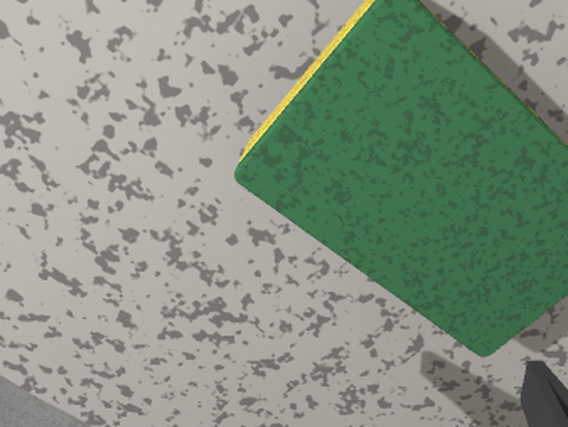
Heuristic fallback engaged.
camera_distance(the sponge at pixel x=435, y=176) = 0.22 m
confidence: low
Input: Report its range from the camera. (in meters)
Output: 0.155 metres
